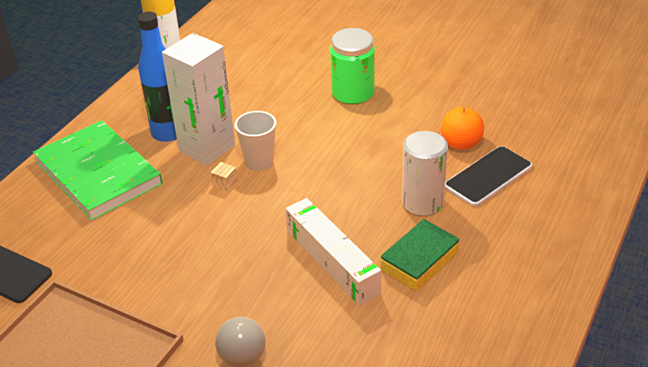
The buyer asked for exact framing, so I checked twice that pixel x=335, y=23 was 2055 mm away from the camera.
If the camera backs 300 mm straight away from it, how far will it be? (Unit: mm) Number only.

2355

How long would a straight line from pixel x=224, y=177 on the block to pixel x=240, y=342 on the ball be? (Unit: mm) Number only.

404

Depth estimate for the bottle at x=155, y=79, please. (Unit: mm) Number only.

1655

